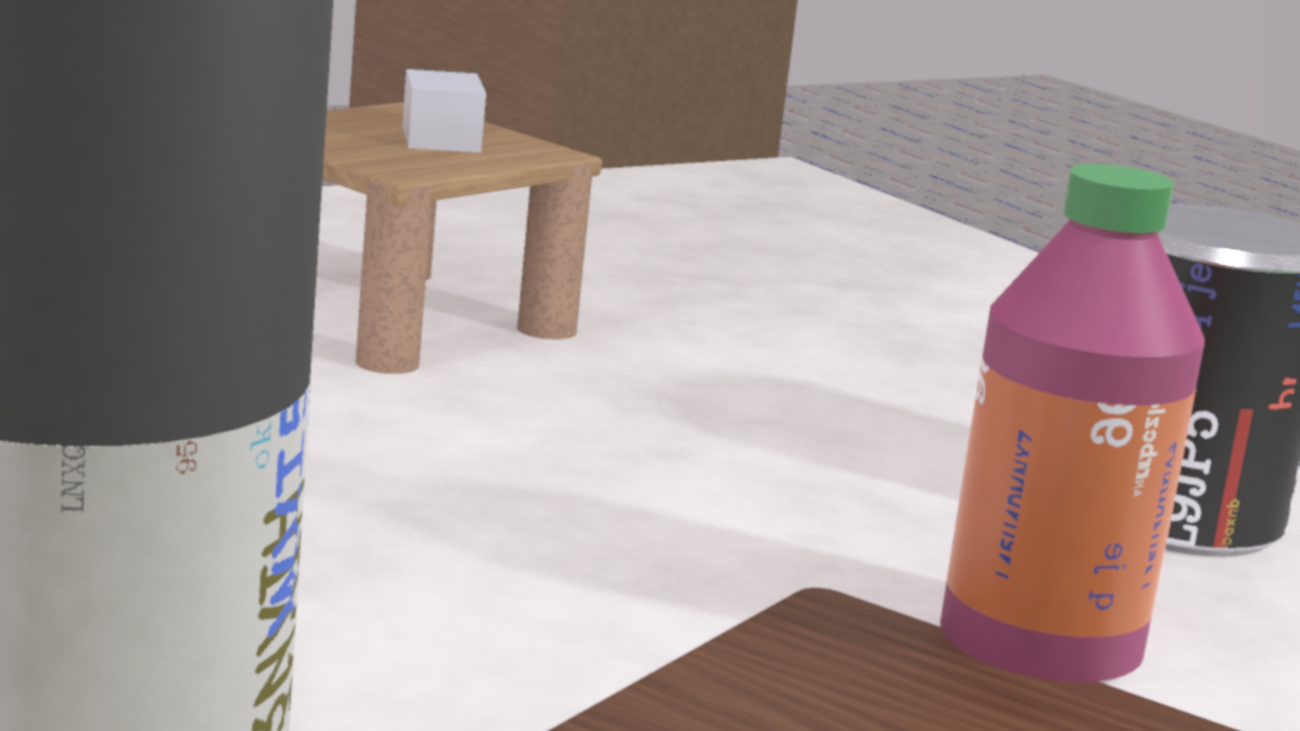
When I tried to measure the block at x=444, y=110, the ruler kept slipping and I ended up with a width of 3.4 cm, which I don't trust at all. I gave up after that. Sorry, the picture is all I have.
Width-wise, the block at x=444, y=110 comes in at 3.3 cm.
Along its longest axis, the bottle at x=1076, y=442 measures 15.5 cm.
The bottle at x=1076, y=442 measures 6.2 cm across.
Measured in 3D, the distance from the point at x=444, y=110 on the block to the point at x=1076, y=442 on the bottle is 36.4 cm.
